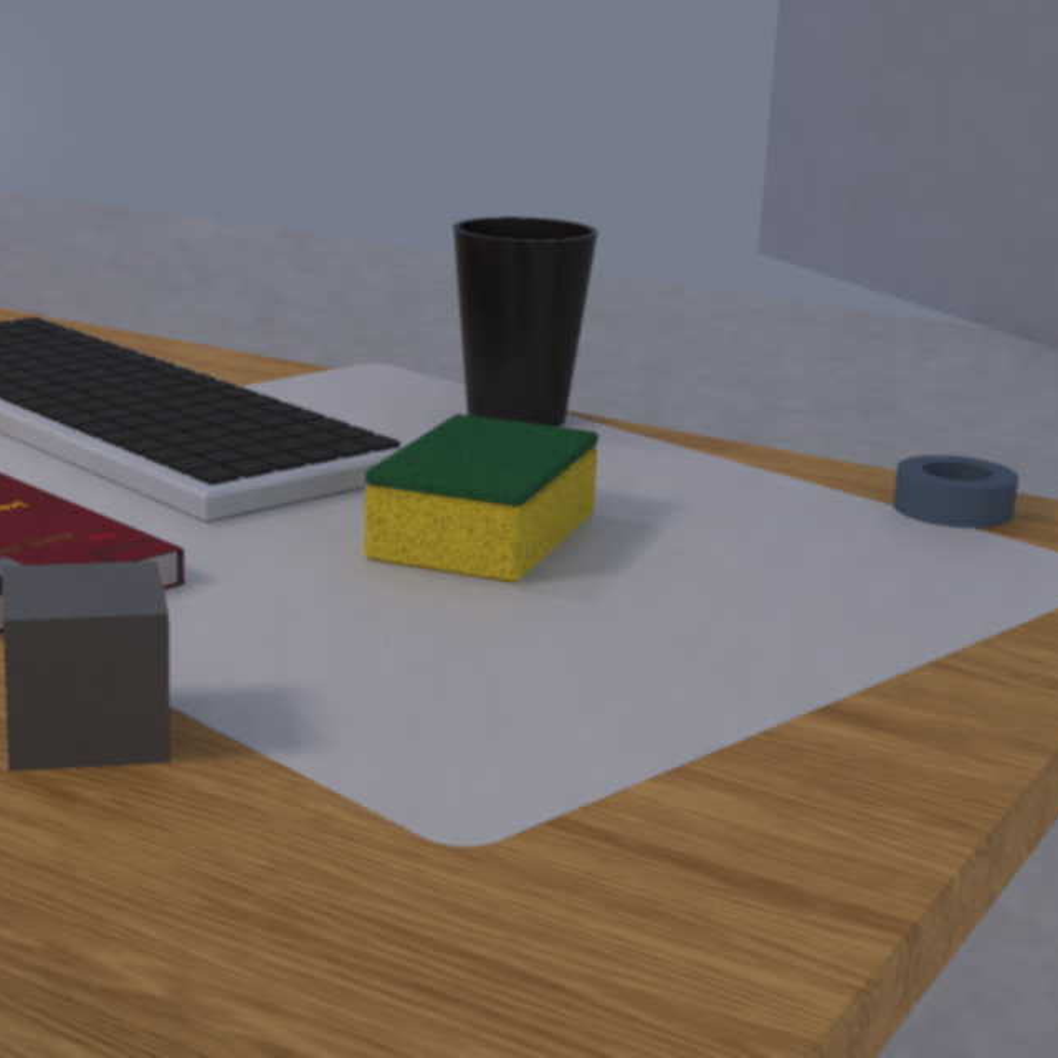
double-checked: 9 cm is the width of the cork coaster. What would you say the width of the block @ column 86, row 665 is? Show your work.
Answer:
Distance from the camera ≈ 62.4 cm
Endpoints: (6, 668), (168, 663)
Size in pixels = √((168 − 6)² + (668 − 663)²) = 162 px
Focal length ≈ 1980 px
Real size = distance from the camera × size in pixels ÷ focal length = 62.4 × 162 ÷ 1980 = 5.1 cm
